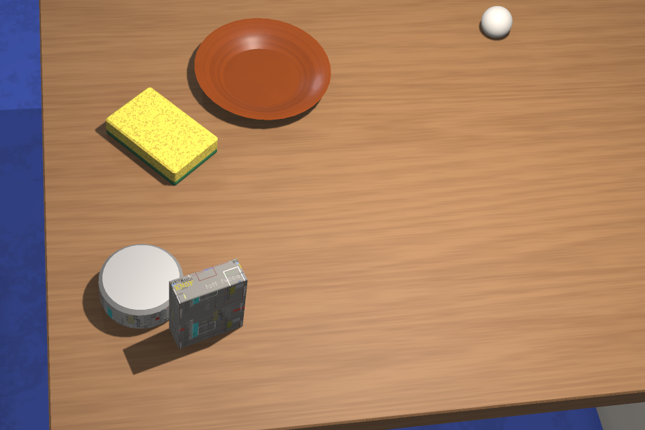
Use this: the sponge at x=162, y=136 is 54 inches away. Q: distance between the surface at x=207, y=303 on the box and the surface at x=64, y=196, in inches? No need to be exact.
11 inches.

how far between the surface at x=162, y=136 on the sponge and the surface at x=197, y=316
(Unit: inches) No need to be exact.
11 inches.

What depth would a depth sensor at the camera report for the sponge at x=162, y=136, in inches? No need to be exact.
54 inches.

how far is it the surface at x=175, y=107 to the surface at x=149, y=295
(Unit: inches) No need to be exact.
11 inches.

